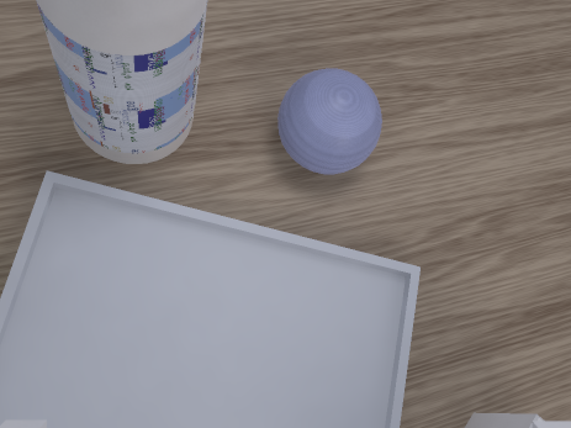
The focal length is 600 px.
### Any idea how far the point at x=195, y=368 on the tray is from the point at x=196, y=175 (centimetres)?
10.4

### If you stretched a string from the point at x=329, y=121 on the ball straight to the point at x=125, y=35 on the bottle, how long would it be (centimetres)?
11.6

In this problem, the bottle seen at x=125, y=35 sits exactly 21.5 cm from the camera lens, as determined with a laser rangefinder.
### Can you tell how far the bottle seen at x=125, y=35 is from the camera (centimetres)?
21.5

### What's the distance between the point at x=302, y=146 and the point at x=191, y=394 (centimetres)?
13.6

